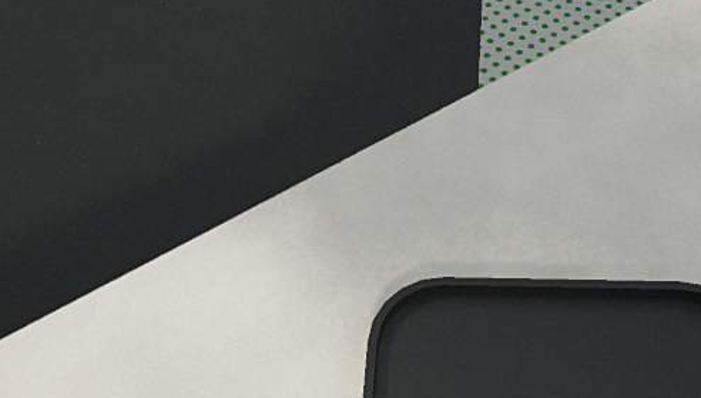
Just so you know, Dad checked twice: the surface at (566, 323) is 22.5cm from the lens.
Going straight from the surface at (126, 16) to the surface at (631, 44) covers 35.6cm.
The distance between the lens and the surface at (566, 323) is 22.5cm.
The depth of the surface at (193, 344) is 23.8cm.
